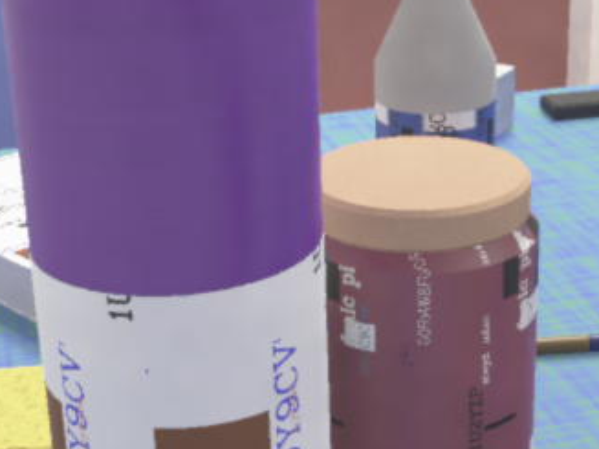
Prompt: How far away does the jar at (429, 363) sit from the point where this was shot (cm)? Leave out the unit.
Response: 47.5

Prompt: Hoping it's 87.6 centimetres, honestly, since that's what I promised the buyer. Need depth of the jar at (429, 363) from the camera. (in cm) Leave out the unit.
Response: 47.5

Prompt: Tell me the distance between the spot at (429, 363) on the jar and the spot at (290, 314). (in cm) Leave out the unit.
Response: 7.7

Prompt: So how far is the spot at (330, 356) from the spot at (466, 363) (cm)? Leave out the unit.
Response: 4.6

